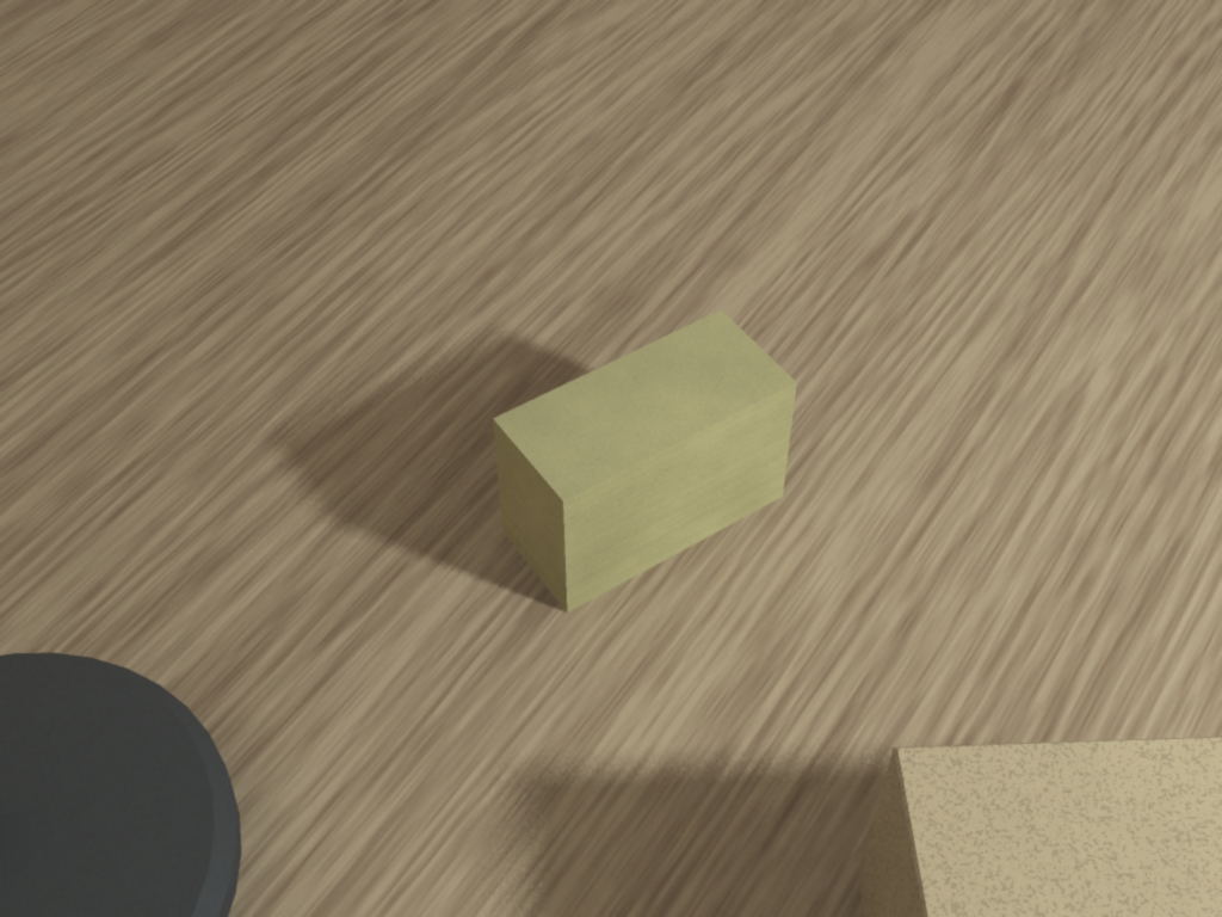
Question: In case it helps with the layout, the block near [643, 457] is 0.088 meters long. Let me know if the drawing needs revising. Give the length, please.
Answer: 0.088 meters

